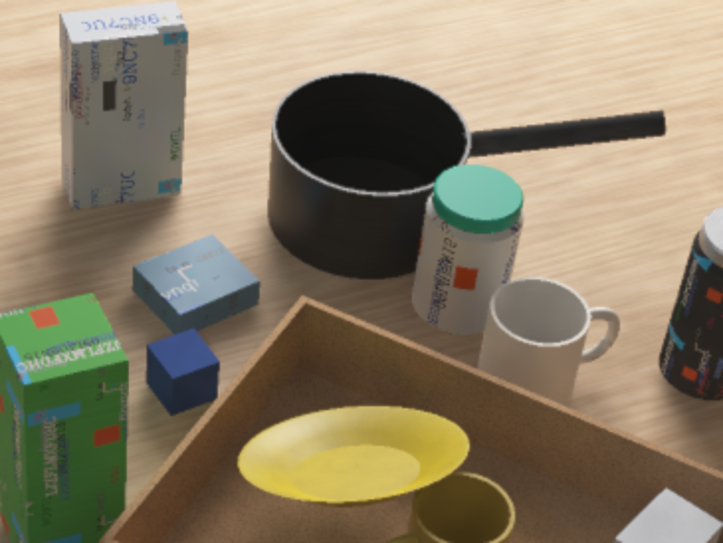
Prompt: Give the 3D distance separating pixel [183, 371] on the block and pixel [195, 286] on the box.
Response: Looks like 0.12 meters.

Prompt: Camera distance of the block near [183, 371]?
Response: 1.54 meters.

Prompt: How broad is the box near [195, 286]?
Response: 0.09 meters, roughly.

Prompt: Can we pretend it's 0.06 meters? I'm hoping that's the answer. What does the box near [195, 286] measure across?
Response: I'd estimate 0.09 meters.

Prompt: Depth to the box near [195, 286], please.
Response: 1.62 meters or so.

